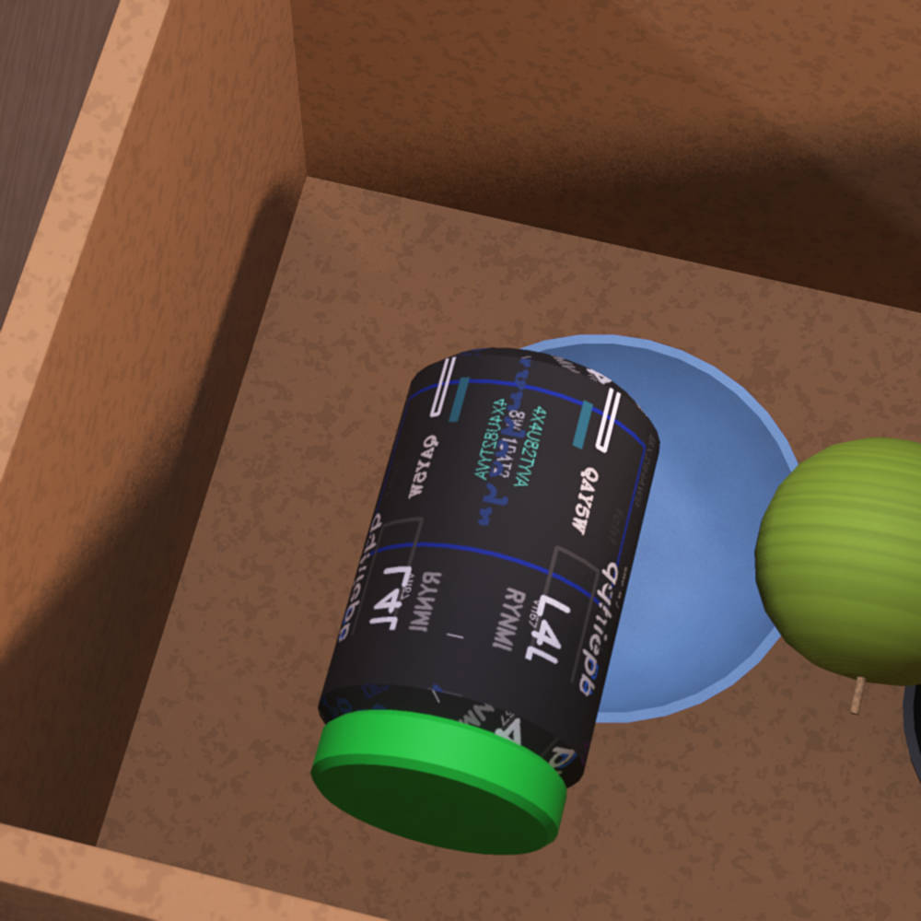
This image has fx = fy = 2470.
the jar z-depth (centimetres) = 63.6
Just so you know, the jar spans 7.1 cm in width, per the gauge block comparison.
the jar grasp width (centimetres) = 7.1
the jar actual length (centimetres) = 13.7
